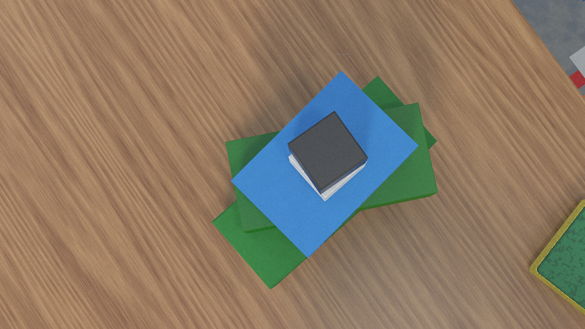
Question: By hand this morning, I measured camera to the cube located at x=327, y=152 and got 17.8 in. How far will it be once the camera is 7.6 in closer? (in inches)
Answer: 10.2

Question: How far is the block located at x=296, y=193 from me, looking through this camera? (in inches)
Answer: 20.1

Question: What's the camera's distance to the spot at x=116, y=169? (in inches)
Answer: 26.8

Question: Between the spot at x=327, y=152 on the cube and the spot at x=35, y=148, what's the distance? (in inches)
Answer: 12.4

